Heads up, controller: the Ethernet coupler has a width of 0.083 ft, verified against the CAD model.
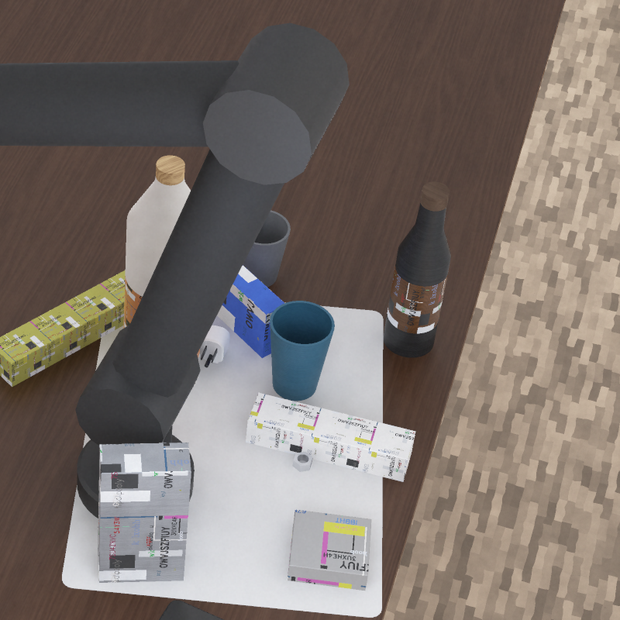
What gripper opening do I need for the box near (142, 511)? 0.3 ft
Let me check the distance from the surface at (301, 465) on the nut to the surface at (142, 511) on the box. 0.8 ft
